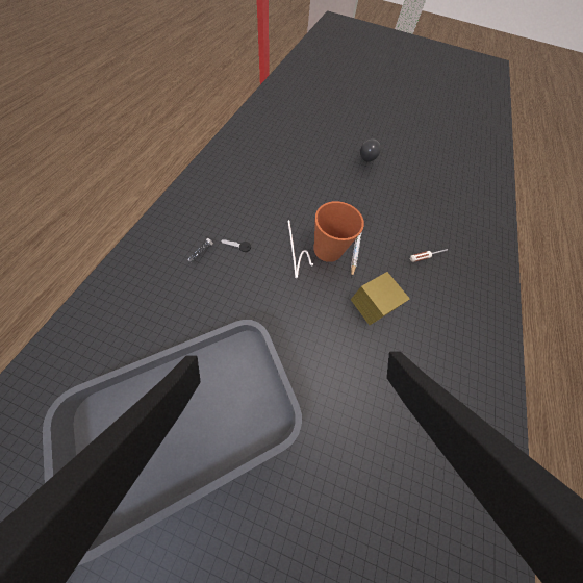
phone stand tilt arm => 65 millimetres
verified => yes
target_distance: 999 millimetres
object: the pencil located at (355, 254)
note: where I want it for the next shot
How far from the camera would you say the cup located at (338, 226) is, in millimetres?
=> 390
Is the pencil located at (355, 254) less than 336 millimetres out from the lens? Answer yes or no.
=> No.
